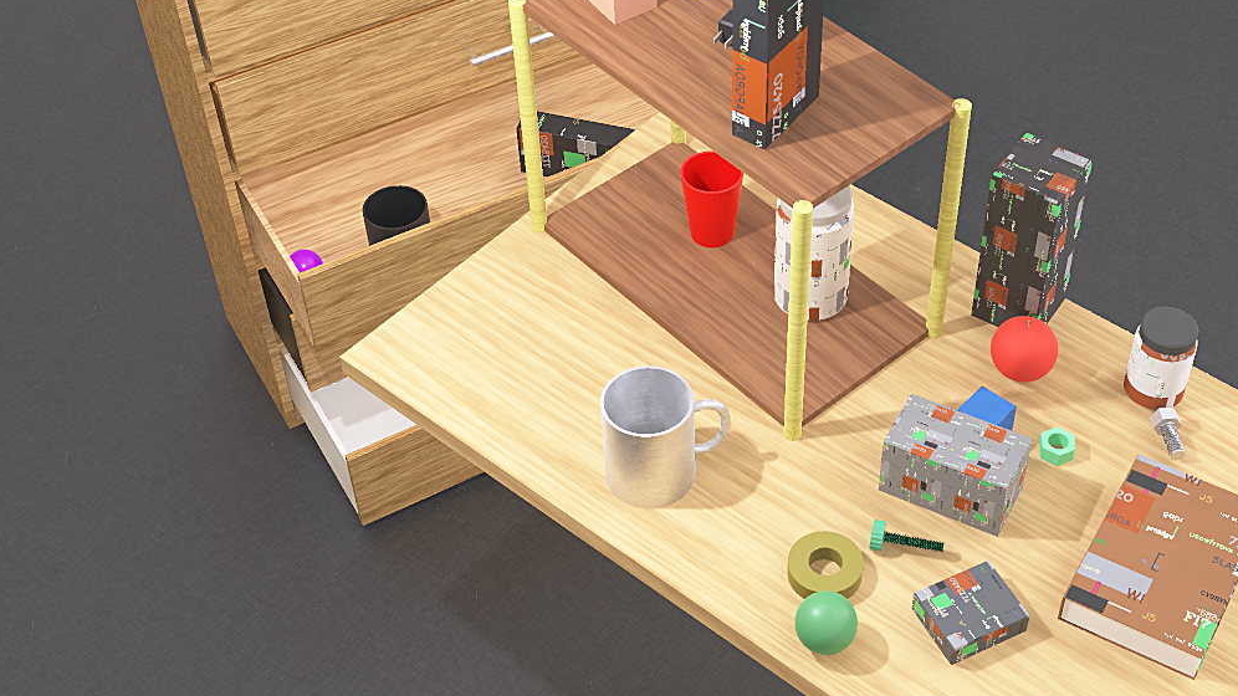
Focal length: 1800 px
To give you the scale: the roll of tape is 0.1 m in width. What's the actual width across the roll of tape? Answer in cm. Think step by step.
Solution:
Actual size ≈ 10.0 cm (your figure)
So the width is 10.0 cm.
